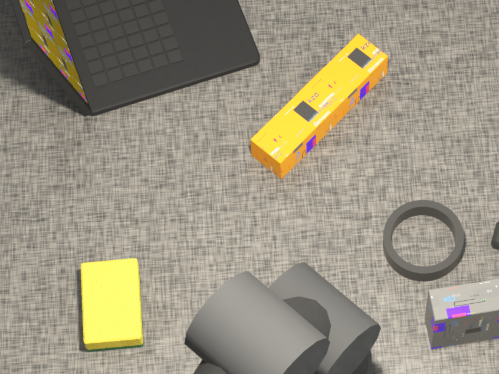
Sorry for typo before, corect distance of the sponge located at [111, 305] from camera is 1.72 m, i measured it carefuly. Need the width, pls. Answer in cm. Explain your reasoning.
Depth = 172.0 cm (from the question)
Edge pixels: (83, 306), (141, 303)
Size in the image = √((141 − 83)² + (306 − 303)²) = 58 px
Focal length ≈ 1740 px
Physical size = depth × size in the image / focal length = 172.0 × 58 / 1740 = 5.7 cm
